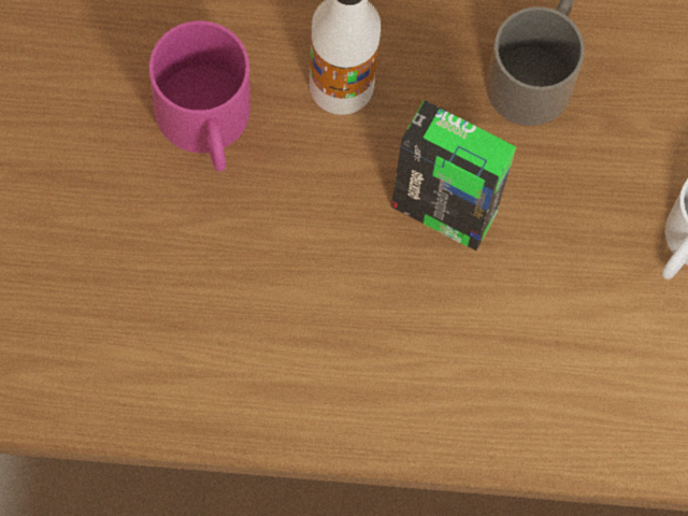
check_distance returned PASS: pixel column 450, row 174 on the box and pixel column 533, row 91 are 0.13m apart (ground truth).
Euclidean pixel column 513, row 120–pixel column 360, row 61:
0.16m.
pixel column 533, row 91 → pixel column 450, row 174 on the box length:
0.13m.
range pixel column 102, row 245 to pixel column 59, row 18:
0.2m.
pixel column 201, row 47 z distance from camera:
1.89m.
